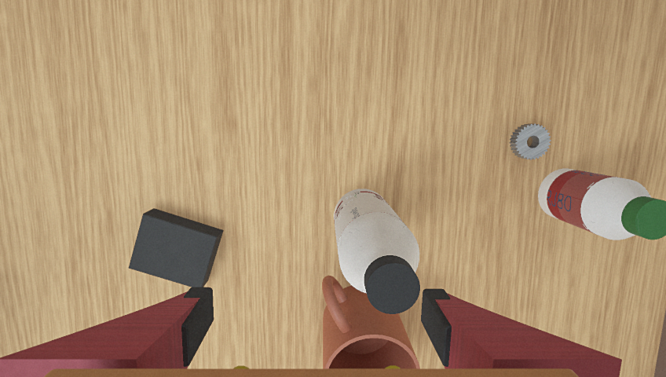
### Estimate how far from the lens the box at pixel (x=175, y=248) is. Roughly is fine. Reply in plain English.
Relative to the camera, the box at pixel (x=175, y=248) sits at a depth of 14 inches.

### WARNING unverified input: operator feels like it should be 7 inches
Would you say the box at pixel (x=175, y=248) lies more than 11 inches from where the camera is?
Yep

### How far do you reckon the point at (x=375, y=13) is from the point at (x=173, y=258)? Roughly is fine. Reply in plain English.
Measured point to point, the point at (x=375, y=13) and the point at (x=173, y=258) are 12 inches apart.

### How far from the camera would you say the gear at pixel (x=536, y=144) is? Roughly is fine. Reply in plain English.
The scene depth at the gear at pixel (x=536, y=144) is 14 inches.

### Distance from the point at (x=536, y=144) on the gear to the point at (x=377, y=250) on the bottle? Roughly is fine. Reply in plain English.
The segment joining the point at (x=377, y=250) on the bottle and the point at (x=536, y=144) on the gear has a length of 9 inches.

